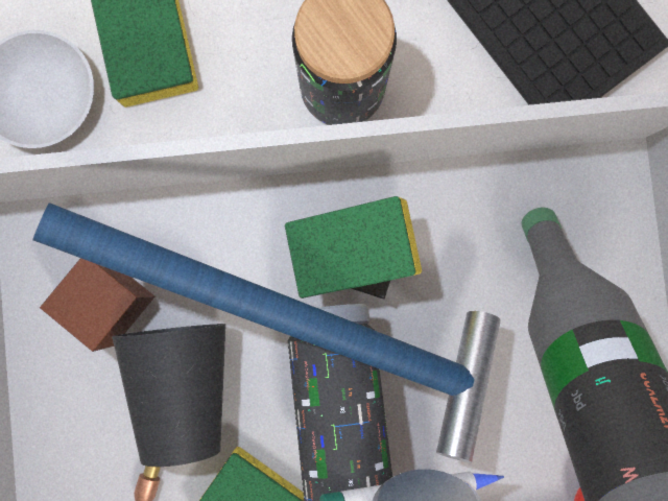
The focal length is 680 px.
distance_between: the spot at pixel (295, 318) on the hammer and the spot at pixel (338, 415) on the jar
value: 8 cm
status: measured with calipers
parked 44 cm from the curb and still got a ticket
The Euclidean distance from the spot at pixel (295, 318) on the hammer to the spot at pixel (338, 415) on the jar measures 8 cm.
